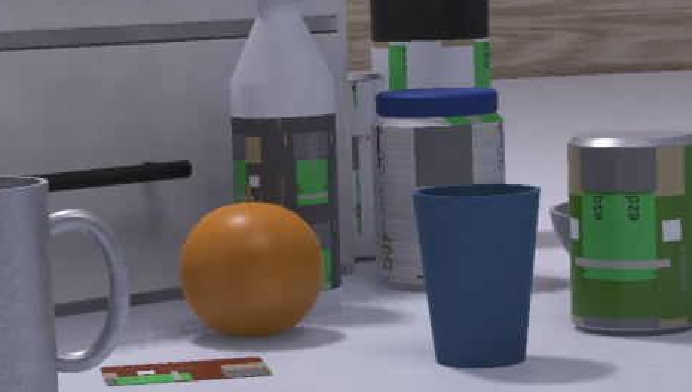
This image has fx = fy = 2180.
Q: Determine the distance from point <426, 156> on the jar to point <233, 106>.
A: 14 centimetres
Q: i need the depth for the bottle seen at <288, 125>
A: 130.3 centimetres
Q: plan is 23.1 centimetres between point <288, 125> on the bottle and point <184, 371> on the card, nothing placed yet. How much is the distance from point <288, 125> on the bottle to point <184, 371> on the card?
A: 21.3 centimetres
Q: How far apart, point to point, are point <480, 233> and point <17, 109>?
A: 34.1 centimetres
